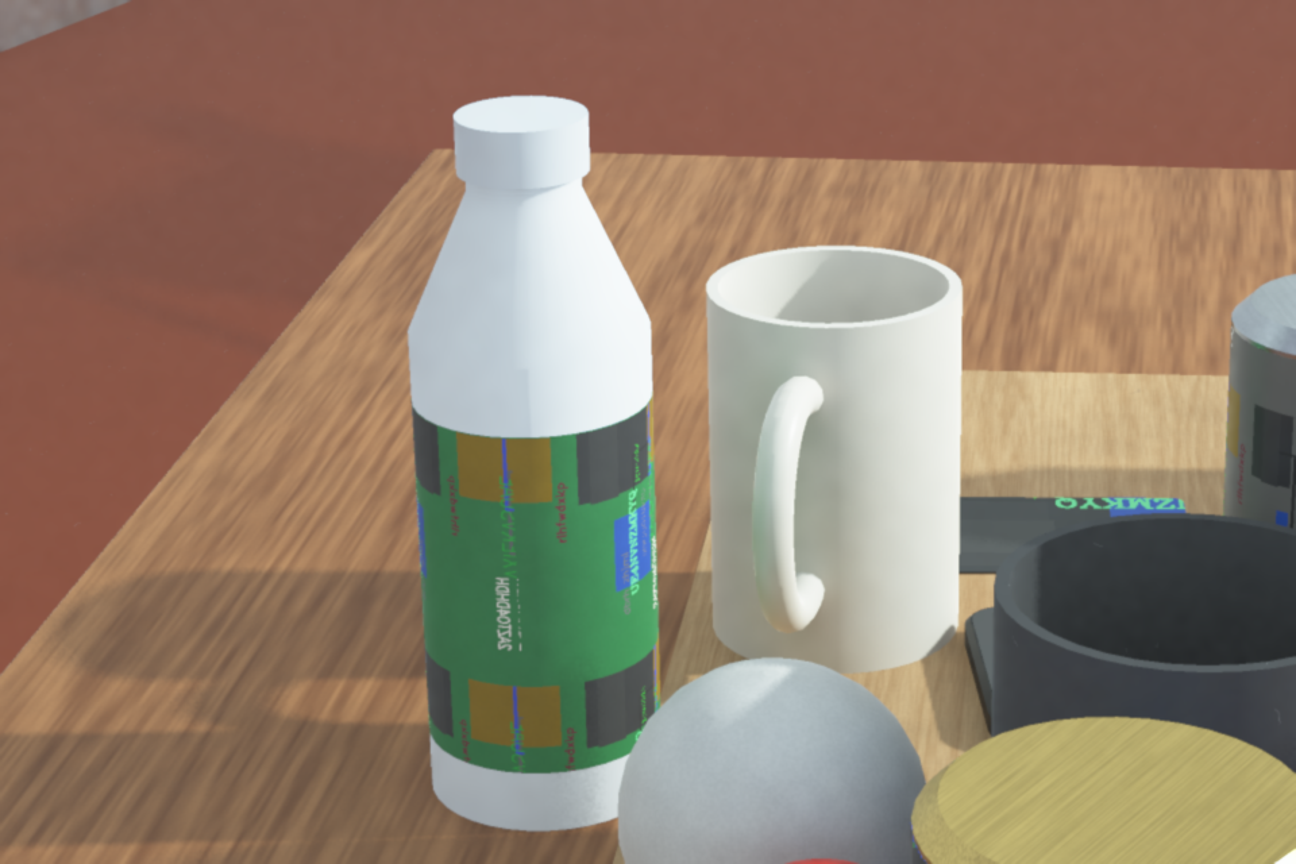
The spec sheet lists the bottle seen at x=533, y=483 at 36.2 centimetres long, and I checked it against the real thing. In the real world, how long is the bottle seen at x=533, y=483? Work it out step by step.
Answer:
Actual size = 36.2 cm (given)
So the length is 36.2 cm.
